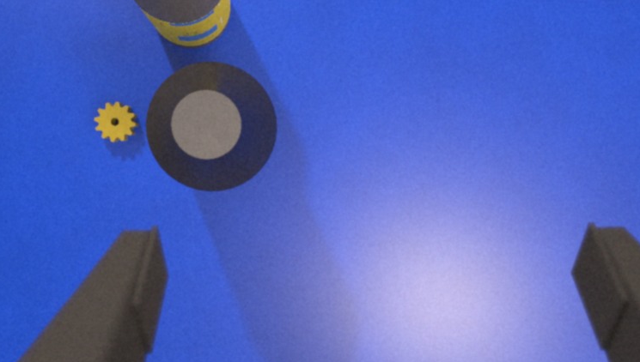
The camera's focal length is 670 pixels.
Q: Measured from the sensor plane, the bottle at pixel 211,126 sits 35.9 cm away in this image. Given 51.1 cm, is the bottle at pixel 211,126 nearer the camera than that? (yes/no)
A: Yes.
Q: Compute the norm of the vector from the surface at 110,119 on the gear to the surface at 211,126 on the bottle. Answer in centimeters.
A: Approximately 24.3 cm.
